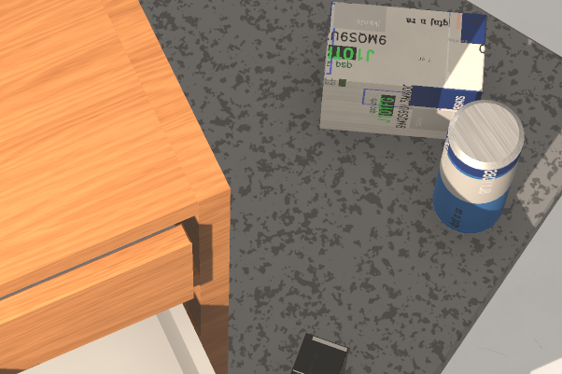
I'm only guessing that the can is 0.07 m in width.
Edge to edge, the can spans 0.05 m.
